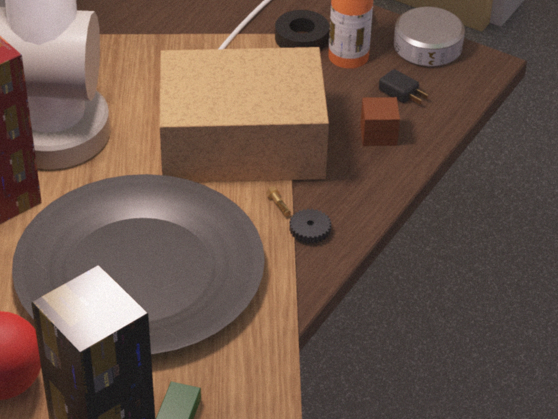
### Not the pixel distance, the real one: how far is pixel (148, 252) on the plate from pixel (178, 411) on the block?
About 0.23 m apart.

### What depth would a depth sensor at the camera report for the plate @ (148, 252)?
Roughly 1.47 m.

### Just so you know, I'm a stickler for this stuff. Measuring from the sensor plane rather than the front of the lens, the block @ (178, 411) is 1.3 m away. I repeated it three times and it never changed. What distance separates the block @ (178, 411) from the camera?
According to the information above, 1.3 m.

